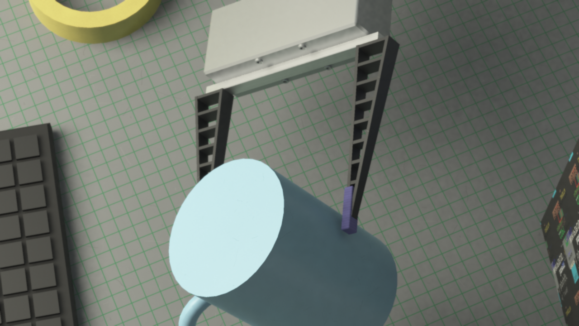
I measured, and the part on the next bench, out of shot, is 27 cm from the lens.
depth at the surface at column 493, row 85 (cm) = 100.4
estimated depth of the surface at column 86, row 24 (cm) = 99.6
